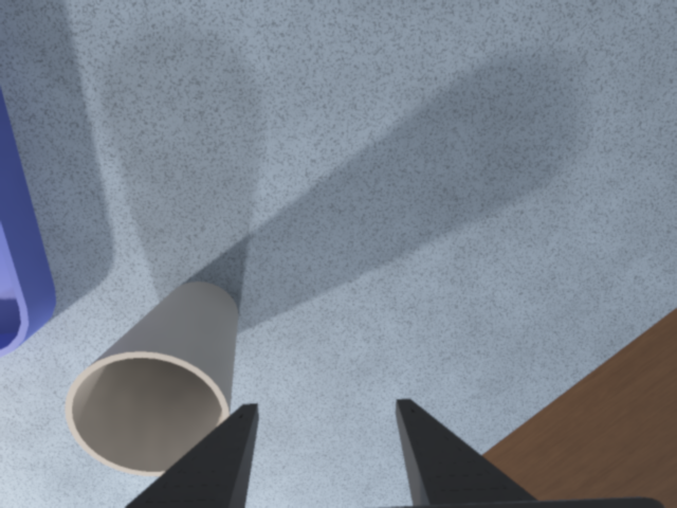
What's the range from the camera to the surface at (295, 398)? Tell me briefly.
The surface at (295, 398) sits about 31.2 centimeters away.
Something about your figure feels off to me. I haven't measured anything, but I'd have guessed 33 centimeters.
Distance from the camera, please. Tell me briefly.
31.2 centimeters or so.
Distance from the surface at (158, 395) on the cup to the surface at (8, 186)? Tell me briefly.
About 14.9 centimeters, straight-line.
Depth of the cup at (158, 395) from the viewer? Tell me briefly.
Looks like 23.7 centimeters.
